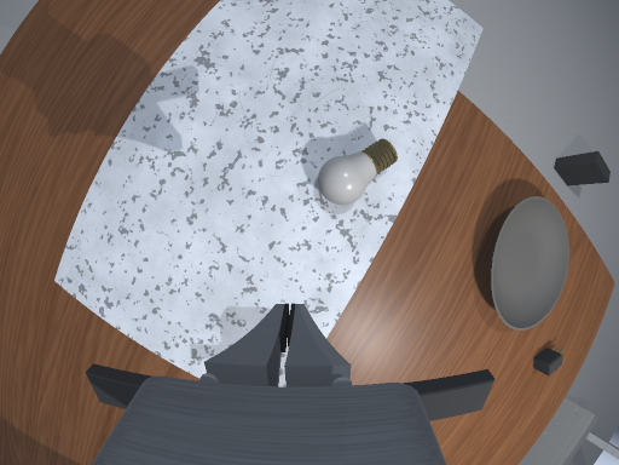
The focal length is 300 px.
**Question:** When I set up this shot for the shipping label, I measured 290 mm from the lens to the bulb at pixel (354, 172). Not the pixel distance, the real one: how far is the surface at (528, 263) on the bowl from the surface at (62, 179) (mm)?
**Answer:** I get 697 mm.

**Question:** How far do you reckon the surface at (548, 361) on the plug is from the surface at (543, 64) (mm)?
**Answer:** I get 1968 mm.

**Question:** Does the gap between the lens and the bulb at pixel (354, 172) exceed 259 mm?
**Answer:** Yes

